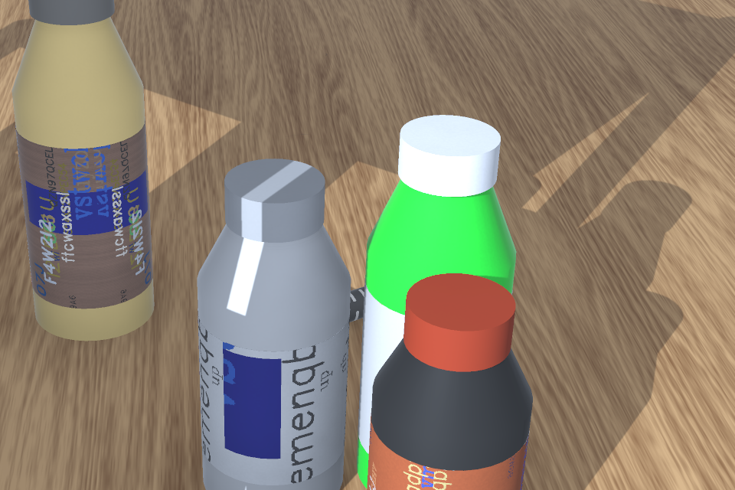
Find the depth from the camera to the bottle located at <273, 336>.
About 15 inches from the camera.
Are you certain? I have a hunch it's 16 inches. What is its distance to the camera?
Close to 15 inches.
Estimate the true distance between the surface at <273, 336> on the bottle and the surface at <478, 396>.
Around 3 inches.
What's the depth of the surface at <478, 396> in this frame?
Maybe 13 inches.
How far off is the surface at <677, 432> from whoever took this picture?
Roughly 18 inches.
